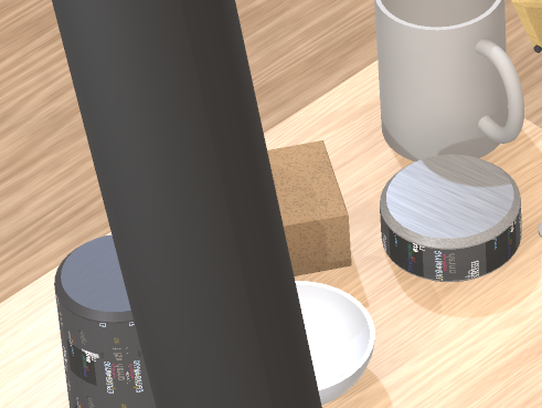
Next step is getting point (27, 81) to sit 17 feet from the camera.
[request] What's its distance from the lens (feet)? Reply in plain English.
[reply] Looks like 13 feet.
